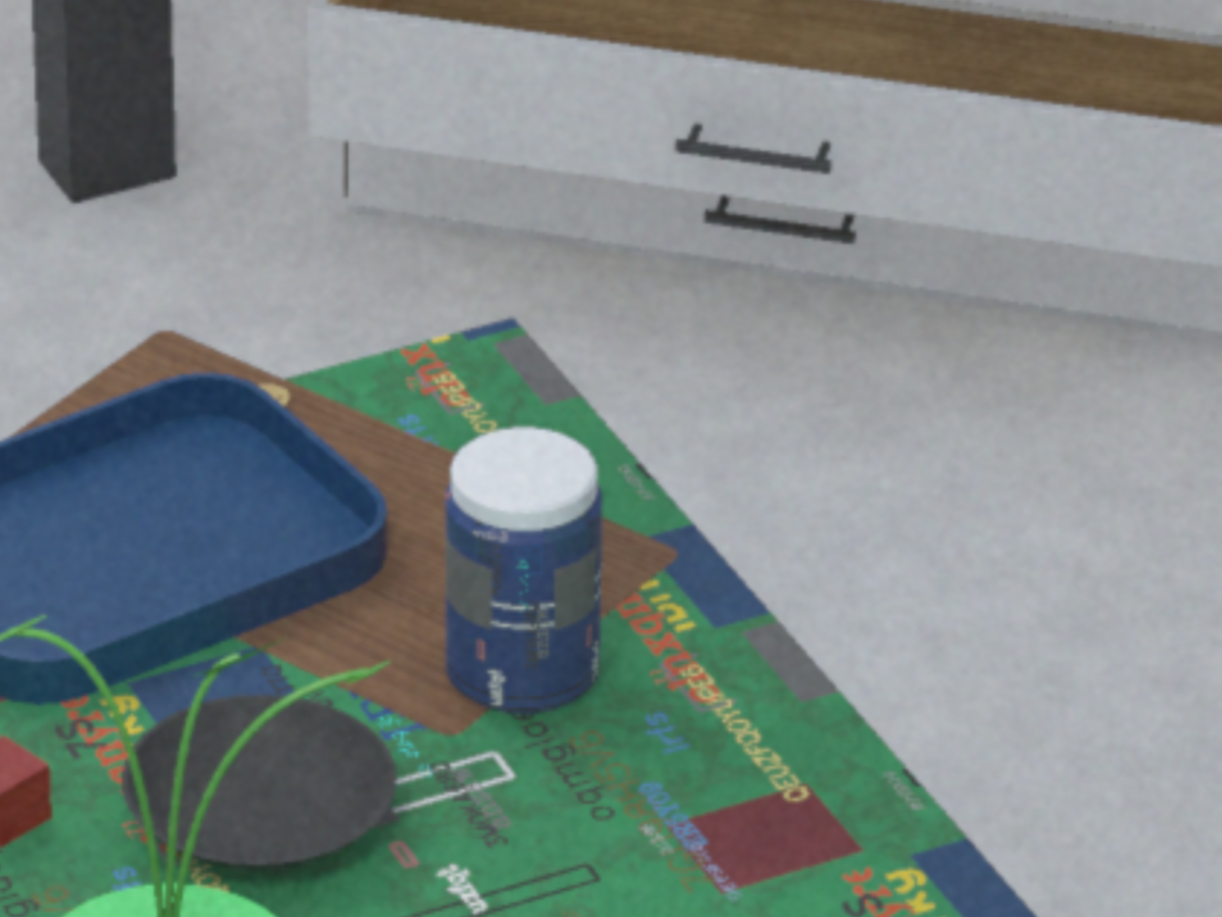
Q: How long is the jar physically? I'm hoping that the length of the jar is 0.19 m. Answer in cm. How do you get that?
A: Depth ≈ 340.2 cm
Edges: (523, 430), (523, 712)
Apparent size = 712 - 430 = 282 px
Focal length ≈ 6420 px
Actual size = depth · apparent size / focal length = 340.2 · 282 / 6420 = 14.9 cm
